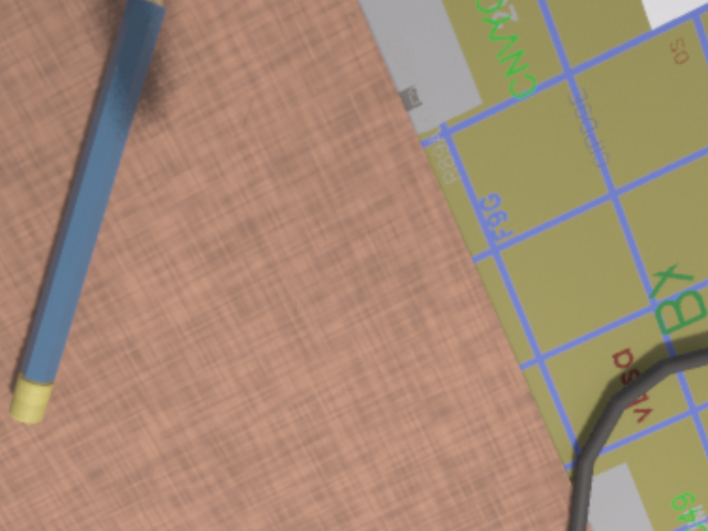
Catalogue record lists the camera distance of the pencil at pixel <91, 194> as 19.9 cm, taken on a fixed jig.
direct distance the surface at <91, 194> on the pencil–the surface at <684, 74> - 15.6 cm
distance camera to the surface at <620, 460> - 24.6 cm
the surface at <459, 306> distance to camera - 22.8 cm
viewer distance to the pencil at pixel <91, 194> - 19.9 cm
